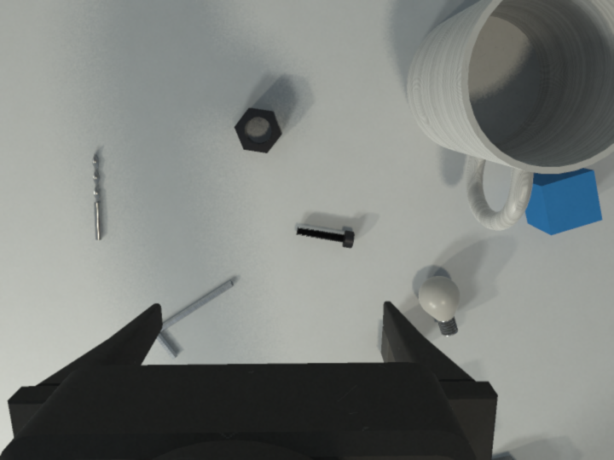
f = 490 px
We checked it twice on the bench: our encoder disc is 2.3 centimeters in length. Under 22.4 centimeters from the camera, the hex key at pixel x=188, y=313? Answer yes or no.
No
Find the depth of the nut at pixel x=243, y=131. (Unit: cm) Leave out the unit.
30.3
